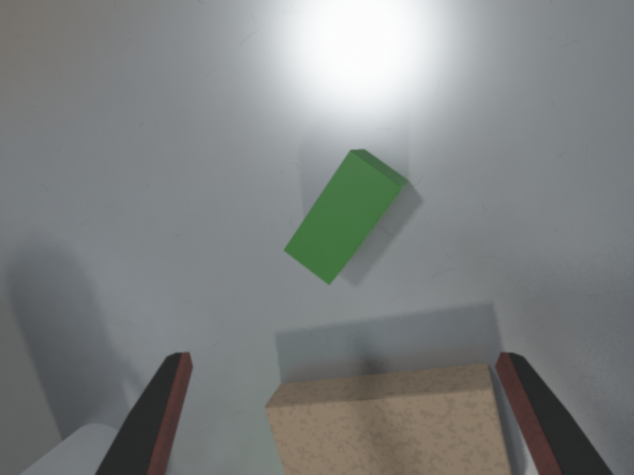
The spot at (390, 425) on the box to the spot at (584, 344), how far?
10.1 cm

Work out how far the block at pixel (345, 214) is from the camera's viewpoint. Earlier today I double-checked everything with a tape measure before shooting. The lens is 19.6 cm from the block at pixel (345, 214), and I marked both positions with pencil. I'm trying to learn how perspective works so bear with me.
19.6 cm

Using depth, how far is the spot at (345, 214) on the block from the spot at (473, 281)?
7.7 cm

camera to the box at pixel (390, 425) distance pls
22 cm

